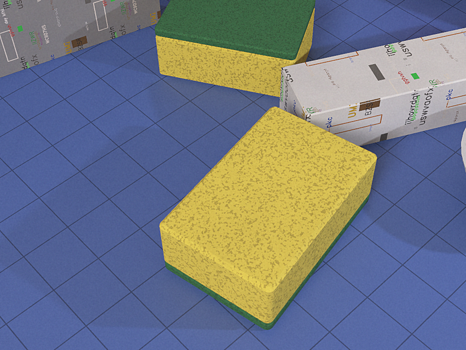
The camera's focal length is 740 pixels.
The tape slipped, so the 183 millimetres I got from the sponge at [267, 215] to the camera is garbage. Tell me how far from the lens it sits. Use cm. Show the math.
Actual span ~ 11.2 cm
Edges: (203, 291), (325, 130)
Apparent span = sqrt((325 - 203)**2 + (291 - 130)**2) = 202 px
Distance from the camera = focal length * actual span / apparent span = 740 * 11.2 / 202 = 41.0 cm
